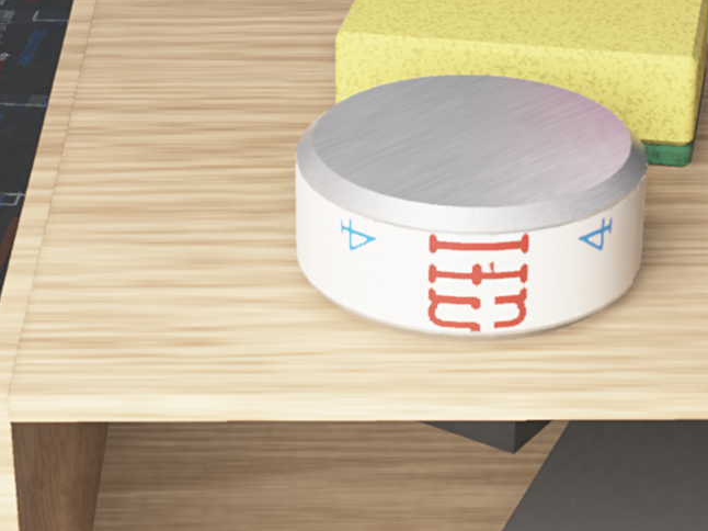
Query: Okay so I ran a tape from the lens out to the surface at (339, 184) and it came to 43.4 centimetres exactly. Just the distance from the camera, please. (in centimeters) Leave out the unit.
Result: 43.4
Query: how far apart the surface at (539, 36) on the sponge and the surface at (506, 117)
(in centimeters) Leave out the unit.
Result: 4.6
